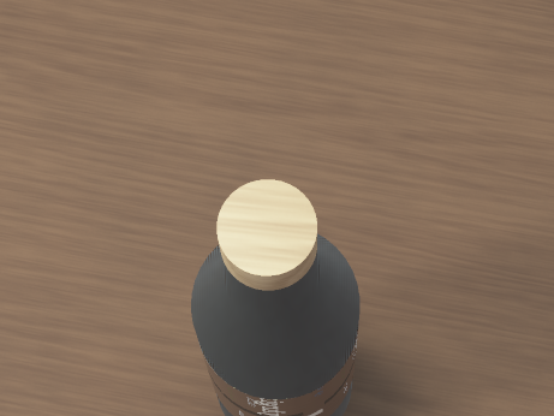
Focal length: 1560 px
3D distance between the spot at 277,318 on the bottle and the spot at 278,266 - 50 mm
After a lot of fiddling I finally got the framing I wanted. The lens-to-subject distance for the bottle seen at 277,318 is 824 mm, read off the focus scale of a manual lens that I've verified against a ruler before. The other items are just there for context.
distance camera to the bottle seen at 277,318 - 824 mm
